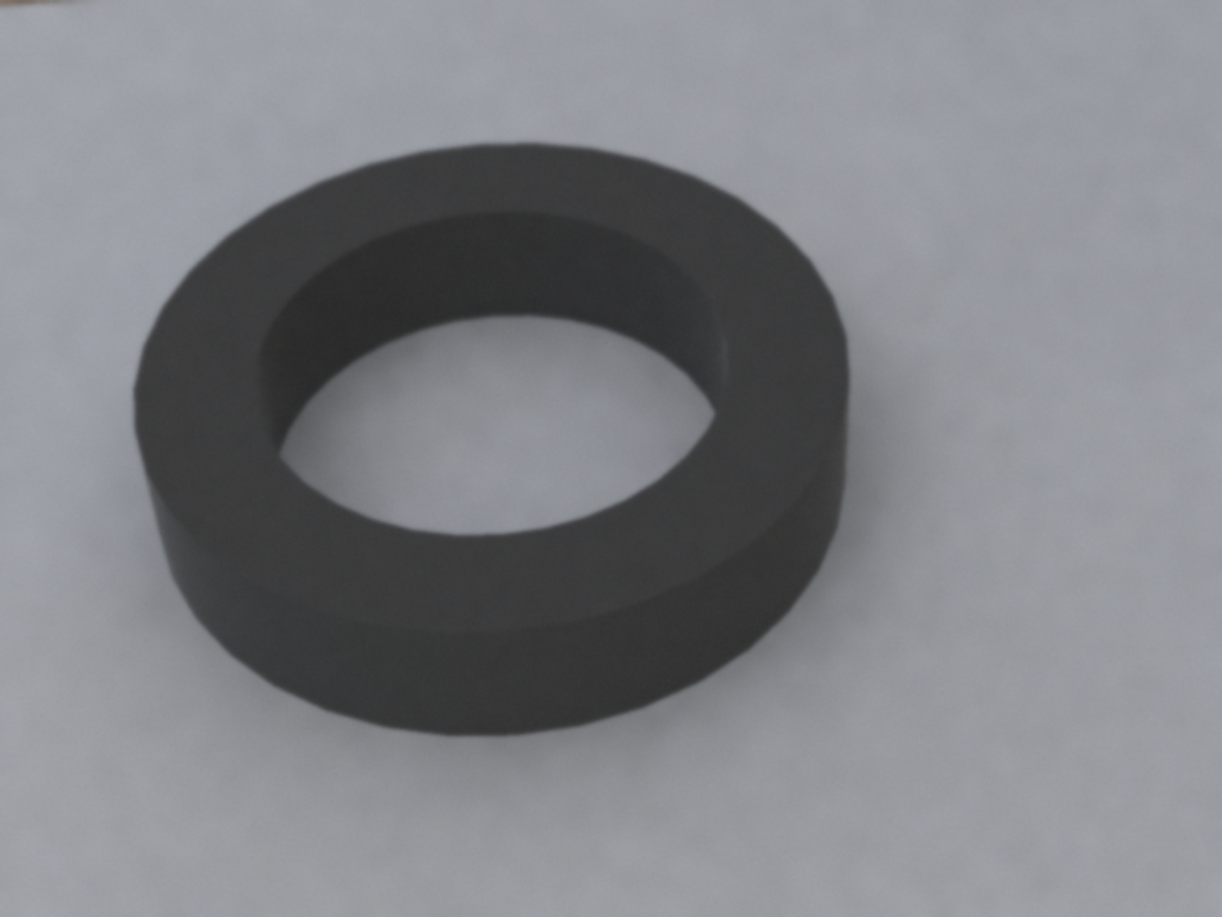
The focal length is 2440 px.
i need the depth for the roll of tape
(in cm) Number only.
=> 36
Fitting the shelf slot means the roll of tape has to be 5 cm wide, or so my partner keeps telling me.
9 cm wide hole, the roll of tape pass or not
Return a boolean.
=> False
